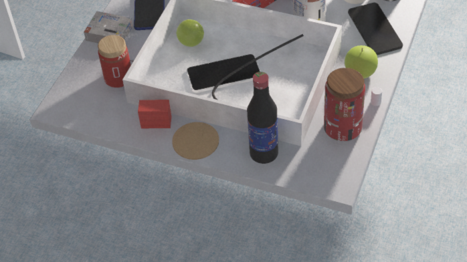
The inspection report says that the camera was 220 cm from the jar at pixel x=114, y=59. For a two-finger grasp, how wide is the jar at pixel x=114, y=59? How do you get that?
Distance = 220.0 cm (your figure)
Opposite edges: (100, 64), (129, 58)
Size in the image = sqrt((129 - 100)^2 + (64 - 58)^2) = 30 px
Focal length: about 930 px
Actual size = distance * size in the image / focal length = 220.0 * 30 / 930 = 7.1 cm
